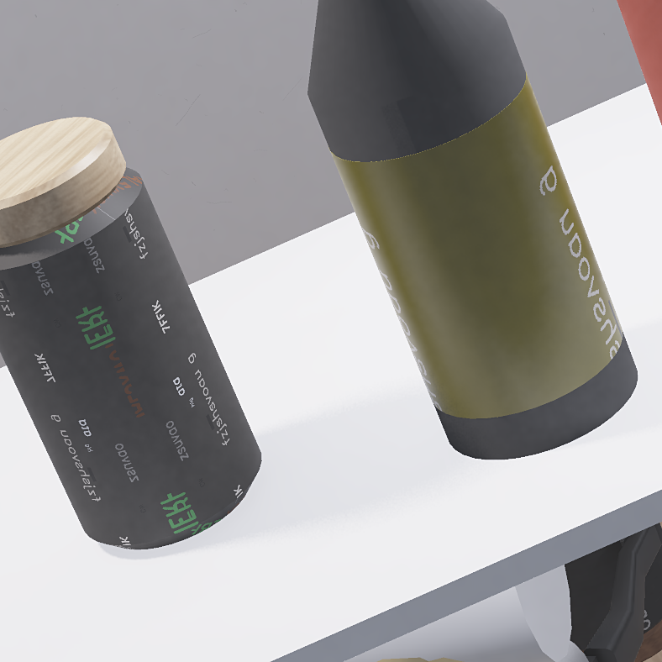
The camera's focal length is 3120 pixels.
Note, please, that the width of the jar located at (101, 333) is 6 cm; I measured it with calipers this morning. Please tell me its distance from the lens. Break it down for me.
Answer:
Physical size ≈ 6.0 cm, as given
Opposite edges: (11, 375), (192, 296)
Size in pixels = √((192 − 11)² + (375 − 296)²) = 197 px
Distance from the camera = focal length × physical size ÷ size in pixels = 3120 × 6.0 ÷ 197 = 95.0 cm
